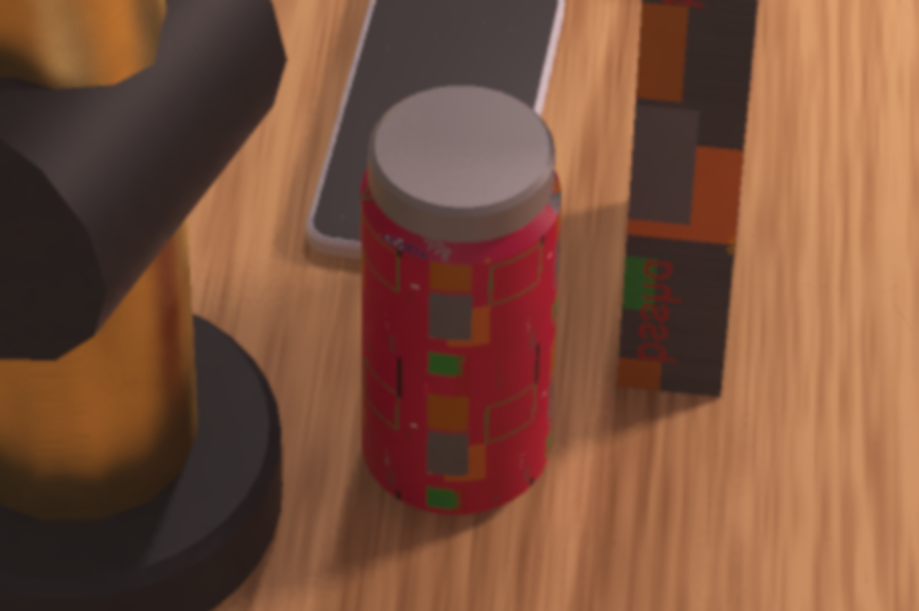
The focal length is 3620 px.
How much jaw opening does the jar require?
60 mm

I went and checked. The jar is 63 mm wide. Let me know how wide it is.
63 mm

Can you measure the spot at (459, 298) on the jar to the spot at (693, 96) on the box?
102 mm

